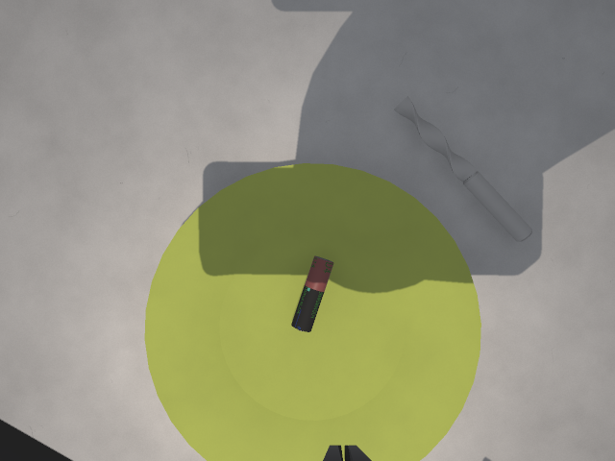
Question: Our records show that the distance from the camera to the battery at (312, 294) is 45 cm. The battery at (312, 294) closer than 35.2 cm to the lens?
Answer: nope

